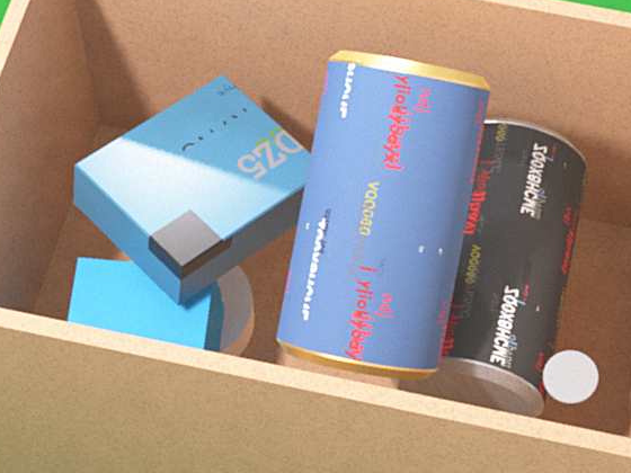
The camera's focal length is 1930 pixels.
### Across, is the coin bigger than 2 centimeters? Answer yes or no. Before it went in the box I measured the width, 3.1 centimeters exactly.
yes

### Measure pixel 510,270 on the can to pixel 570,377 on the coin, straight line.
around 7 centimeters

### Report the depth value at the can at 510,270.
around 112.1 centimeters

